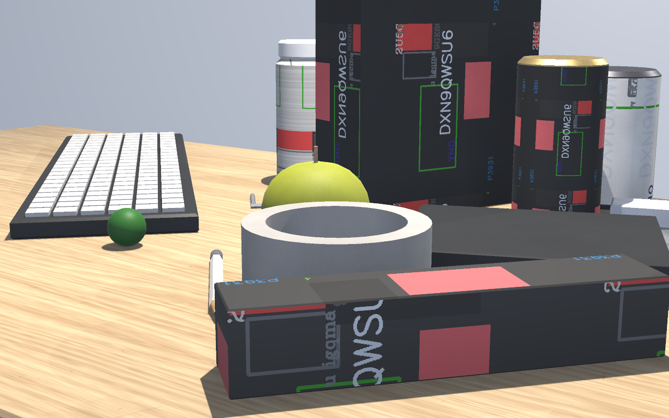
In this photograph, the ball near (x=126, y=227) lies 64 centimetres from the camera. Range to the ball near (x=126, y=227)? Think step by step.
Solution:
Depth ~ 64.0 cm (from the question)
There's nothing to calculate: the depth is 64.0 cm.
